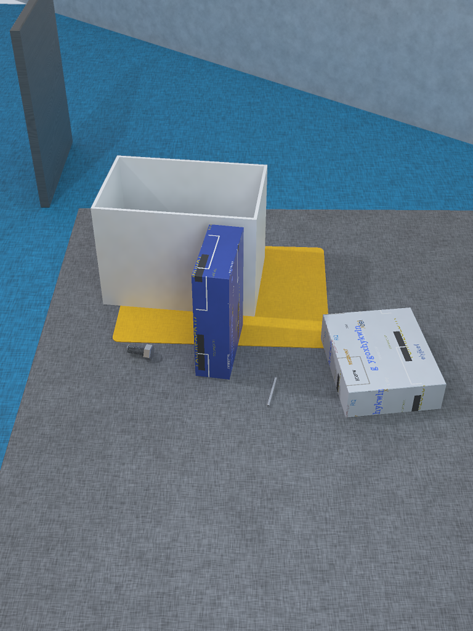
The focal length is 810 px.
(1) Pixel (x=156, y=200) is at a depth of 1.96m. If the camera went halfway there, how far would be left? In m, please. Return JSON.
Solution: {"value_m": 0.98}
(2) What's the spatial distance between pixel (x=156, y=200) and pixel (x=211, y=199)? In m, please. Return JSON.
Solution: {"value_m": 0.14}
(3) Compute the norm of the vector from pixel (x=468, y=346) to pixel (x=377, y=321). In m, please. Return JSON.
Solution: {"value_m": 0.22}
